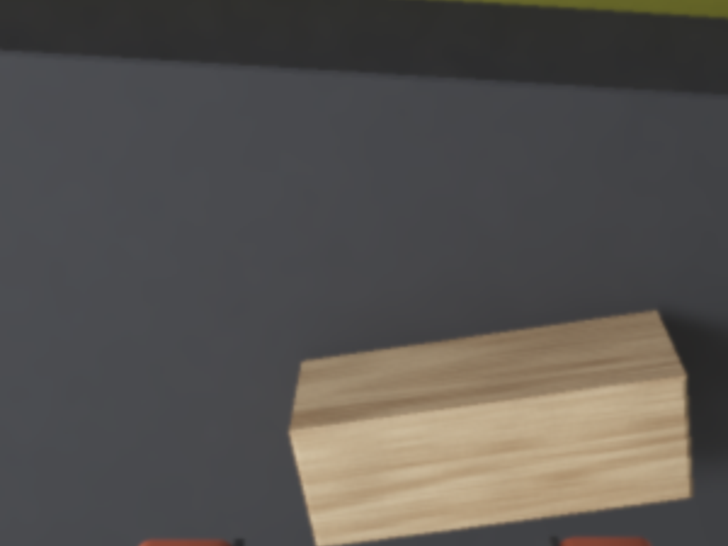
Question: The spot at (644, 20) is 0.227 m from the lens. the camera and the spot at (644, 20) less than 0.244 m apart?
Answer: Yes

